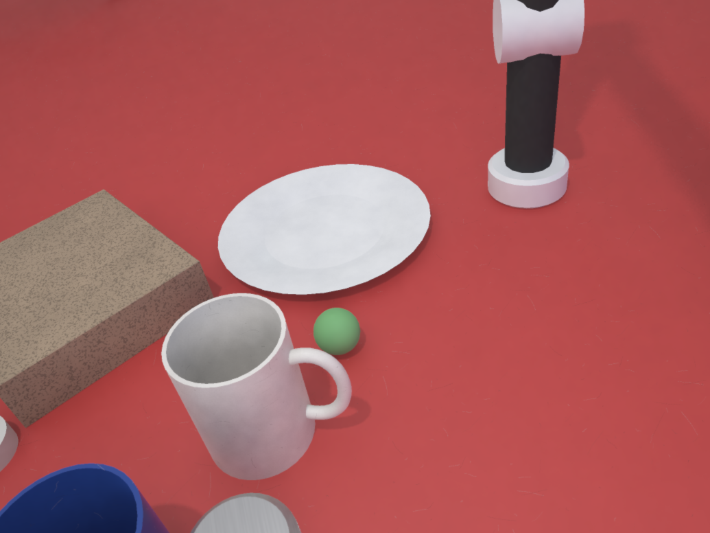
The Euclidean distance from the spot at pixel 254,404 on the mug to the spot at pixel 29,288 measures 308 millimeters.
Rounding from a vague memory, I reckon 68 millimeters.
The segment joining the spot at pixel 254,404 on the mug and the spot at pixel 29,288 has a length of 308 millimeters.
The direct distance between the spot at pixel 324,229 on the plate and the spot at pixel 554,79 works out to 270 millimeters.
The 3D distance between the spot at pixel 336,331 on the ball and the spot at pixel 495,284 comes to 162 millimeters.
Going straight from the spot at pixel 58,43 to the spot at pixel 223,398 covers 1291 millimeters.
